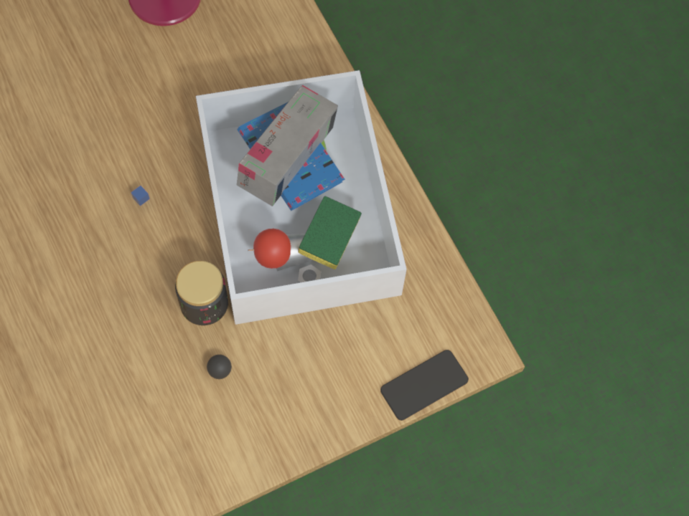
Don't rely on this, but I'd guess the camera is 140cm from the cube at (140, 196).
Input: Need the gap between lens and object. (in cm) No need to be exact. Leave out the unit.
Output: 218
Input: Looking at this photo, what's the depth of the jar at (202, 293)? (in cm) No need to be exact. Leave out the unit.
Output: 202
